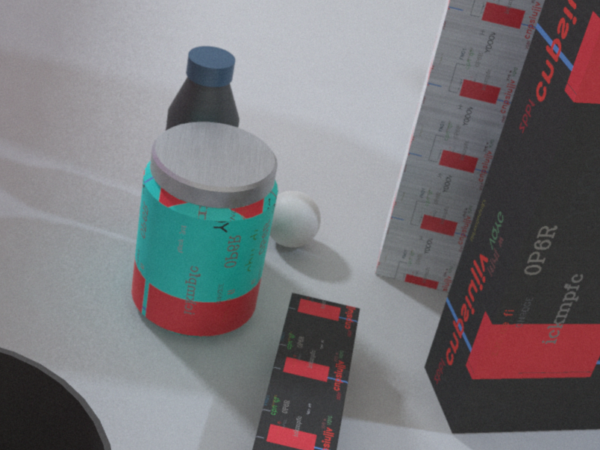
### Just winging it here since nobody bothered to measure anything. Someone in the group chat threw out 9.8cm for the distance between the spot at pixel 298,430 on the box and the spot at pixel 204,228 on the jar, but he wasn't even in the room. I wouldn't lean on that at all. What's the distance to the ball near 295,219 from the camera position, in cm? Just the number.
74.7

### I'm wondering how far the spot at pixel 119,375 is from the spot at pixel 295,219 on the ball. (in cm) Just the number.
17.6

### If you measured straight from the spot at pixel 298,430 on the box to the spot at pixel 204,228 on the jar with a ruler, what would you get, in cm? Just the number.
12.9

